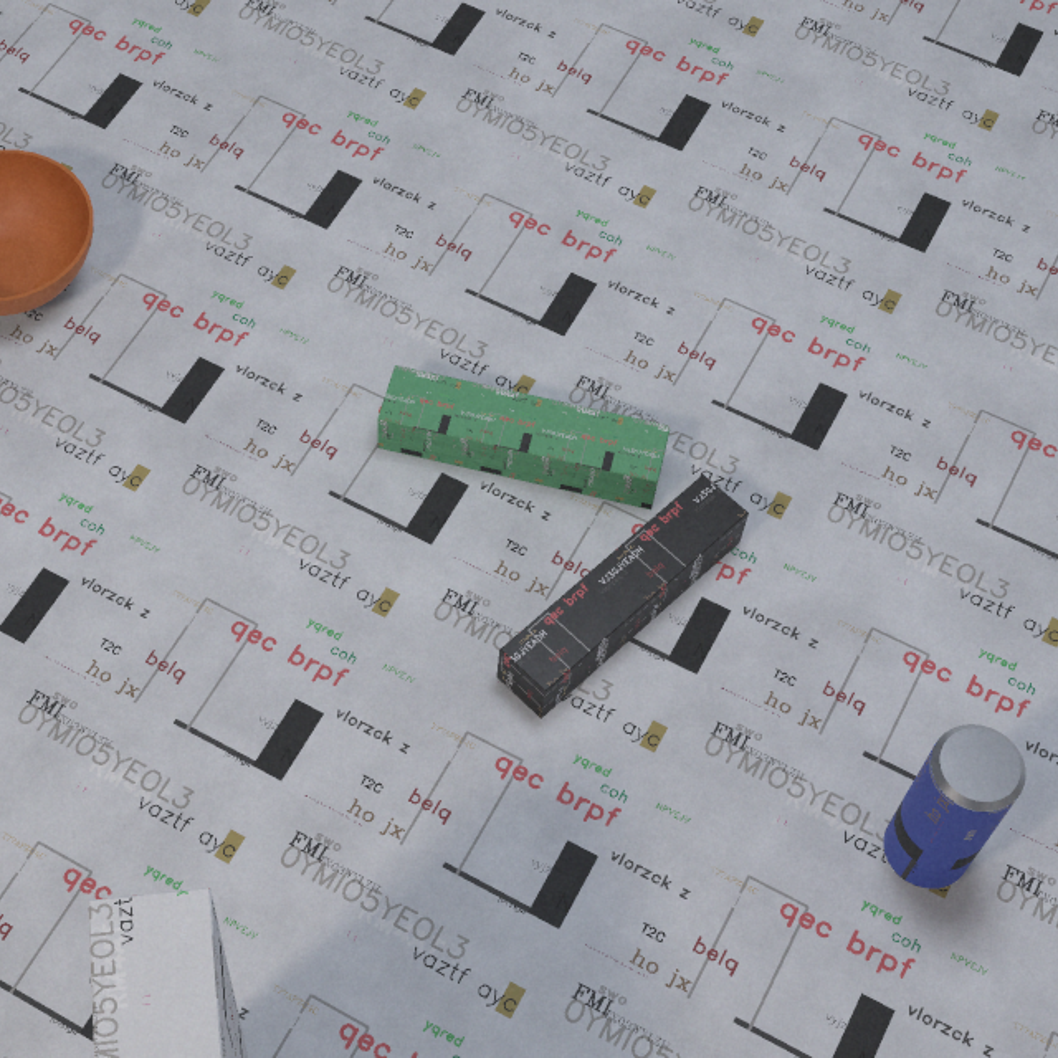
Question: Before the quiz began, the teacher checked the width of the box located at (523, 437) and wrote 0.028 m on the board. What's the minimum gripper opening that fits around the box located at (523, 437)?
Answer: 0.028 m

